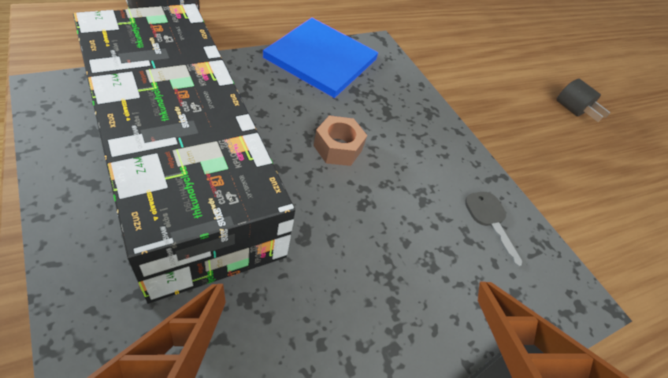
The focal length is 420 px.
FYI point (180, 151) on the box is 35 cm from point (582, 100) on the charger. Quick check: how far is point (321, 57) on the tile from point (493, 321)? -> ~30.1 cm
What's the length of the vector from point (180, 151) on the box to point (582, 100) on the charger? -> 35 cm
